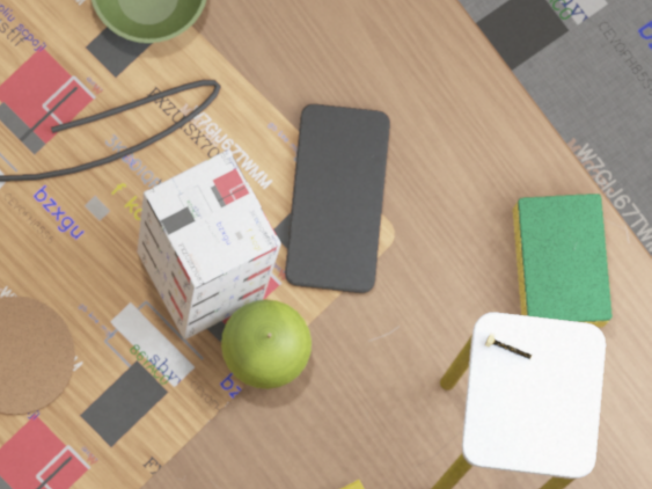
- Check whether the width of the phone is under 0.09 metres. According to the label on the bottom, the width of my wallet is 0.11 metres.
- Yes.
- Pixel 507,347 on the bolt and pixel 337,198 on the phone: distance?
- 0.3 metres.
